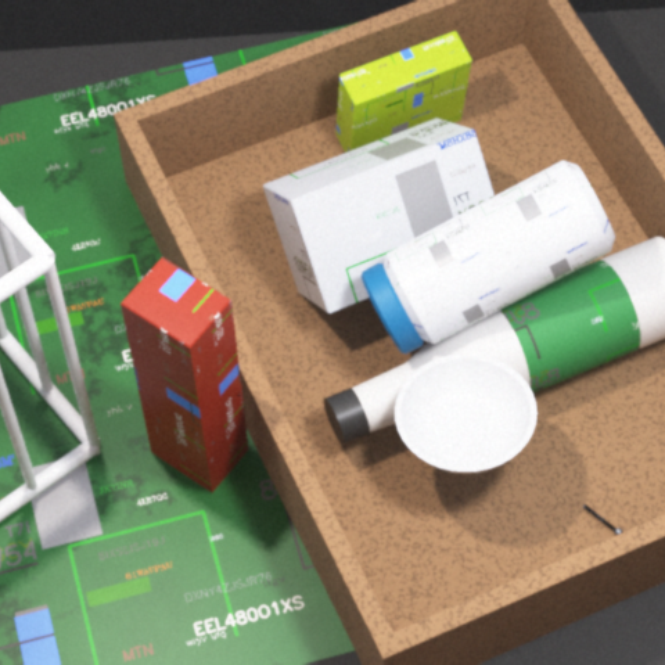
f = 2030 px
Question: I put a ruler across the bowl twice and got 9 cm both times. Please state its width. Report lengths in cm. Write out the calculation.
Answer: Real span = 9.0 cm (your figure)
Answer: 9.0 cm
